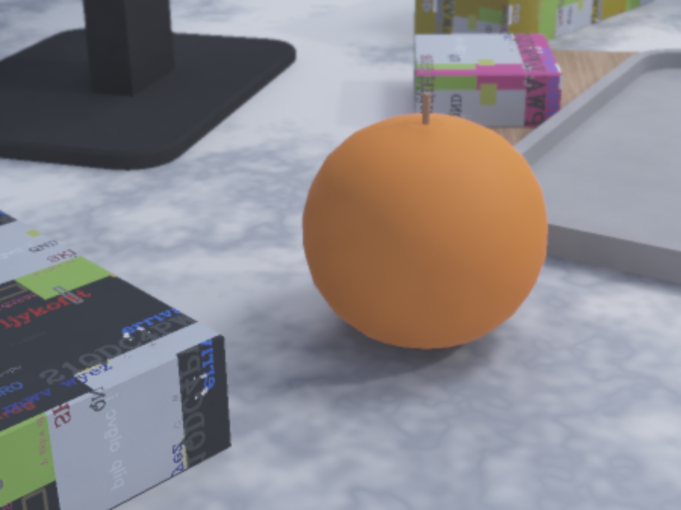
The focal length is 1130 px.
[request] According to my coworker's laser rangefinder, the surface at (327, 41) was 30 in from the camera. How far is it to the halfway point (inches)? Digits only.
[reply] 15
